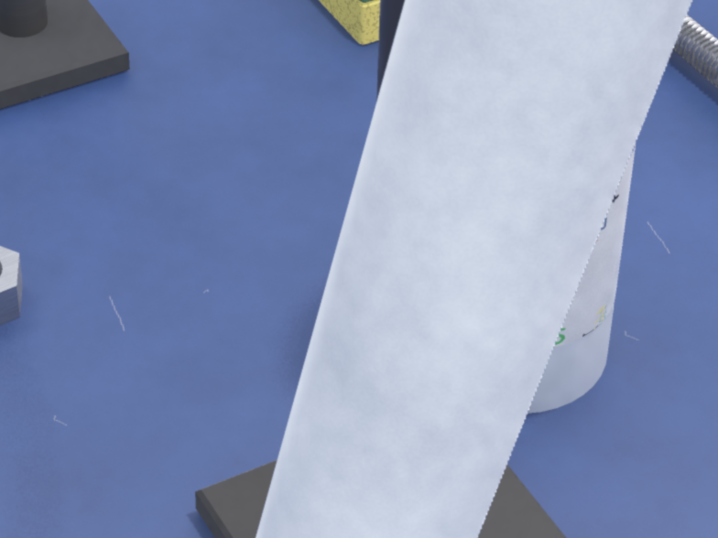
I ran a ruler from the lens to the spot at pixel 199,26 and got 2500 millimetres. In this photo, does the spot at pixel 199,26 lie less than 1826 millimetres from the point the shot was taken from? No.
